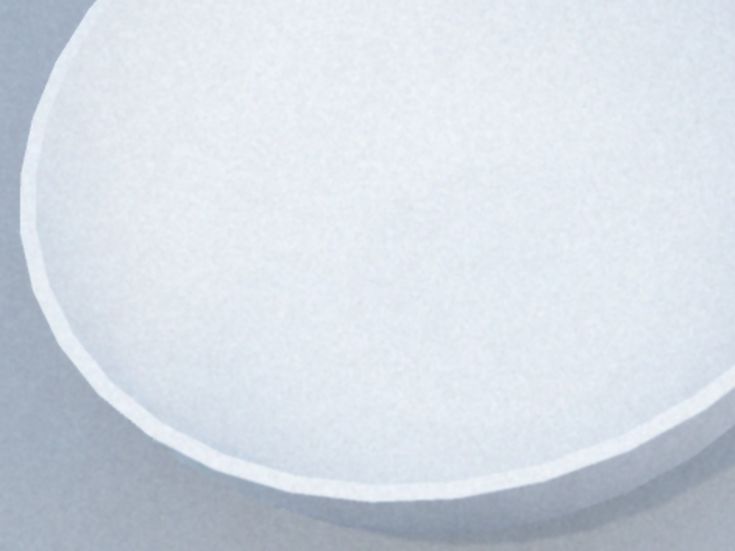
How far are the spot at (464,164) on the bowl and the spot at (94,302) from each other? About 91 mm, straight-line.
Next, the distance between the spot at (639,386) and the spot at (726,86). Looks like 64 mm.
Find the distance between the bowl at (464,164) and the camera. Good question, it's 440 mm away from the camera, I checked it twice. I'll go with the given 440 mm.
